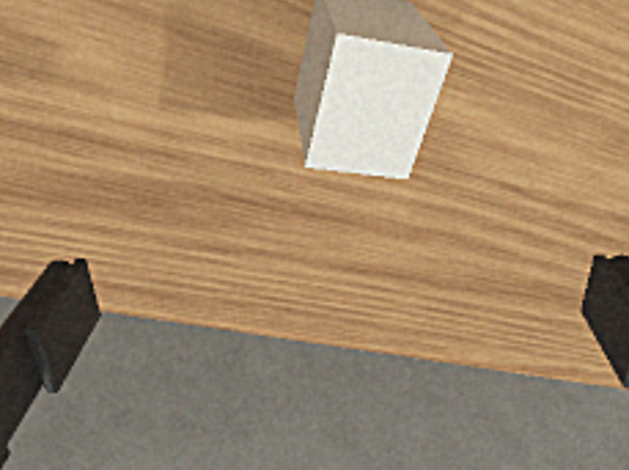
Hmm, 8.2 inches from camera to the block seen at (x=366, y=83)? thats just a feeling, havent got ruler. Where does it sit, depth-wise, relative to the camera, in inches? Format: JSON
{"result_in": 6.4}
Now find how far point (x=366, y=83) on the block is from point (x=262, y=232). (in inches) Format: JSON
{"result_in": 4.6}
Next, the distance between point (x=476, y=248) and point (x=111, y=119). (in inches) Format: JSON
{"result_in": 7.3}
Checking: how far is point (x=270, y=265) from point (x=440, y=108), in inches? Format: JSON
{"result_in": 4.4}
